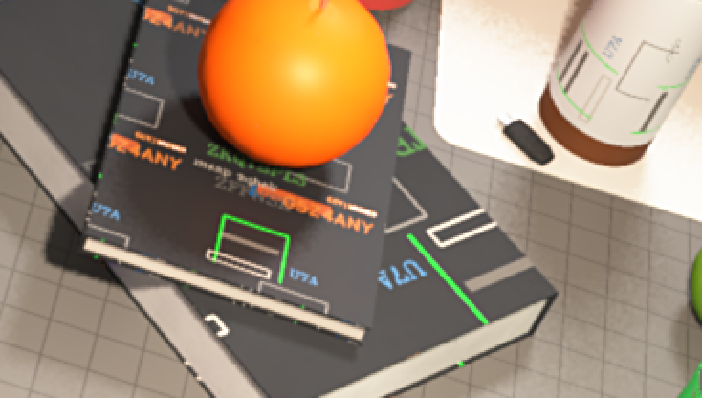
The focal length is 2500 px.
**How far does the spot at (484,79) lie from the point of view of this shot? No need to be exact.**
approximately 1.24 metres

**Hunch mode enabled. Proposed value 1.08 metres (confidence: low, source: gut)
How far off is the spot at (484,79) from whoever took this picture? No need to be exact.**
approximately 1.24 metres

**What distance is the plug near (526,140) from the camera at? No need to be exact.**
approximately 1.21 metres

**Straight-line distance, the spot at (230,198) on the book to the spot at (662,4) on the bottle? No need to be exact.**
approximately 0.23 metres

